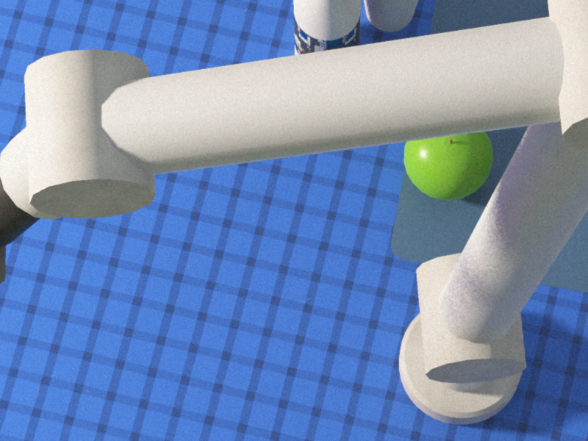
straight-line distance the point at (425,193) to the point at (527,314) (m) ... 0.14
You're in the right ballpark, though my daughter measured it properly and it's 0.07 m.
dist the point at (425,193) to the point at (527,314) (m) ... 0.07
